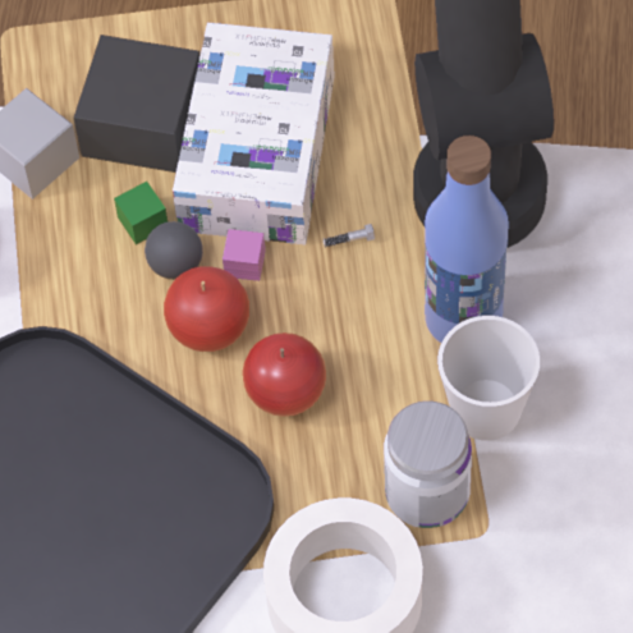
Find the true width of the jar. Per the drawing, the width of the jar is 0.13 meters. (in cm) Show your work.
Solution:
True size = 13.0 cm (as stated)
No estimate is needed, so the answer is 13.0 cm.
